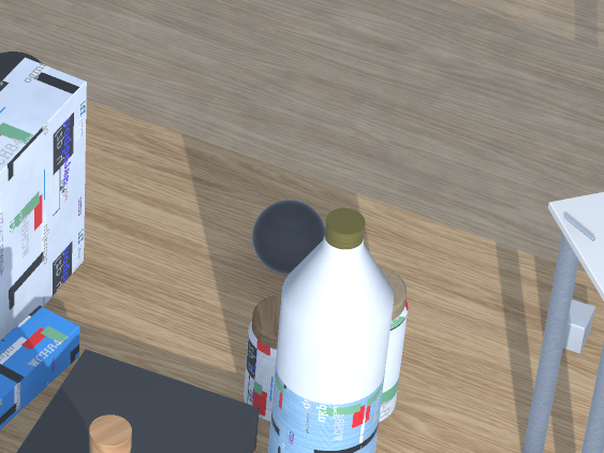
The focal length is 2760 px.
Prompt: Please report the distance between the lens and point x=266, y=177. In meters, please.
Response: about 2.61 meters

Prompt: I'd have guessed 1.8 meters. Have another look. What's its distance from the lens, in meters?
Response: about 2.61 meters

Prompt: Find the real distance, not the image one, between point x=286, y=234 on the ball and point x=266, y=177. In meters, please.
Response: about 0.15 meters

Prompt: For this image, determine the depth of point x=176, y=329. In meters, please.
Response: about 2.45 meters

